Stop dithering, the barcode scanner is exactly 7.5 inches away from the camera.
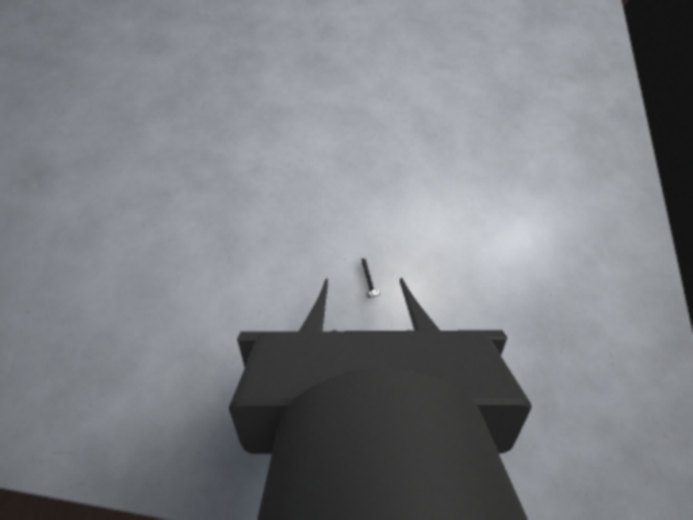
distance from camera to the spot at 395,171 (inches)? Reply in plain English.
Close to 11 inches.
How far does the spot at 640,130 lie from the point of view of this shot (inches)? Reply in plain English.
It's 12.1 inches away.
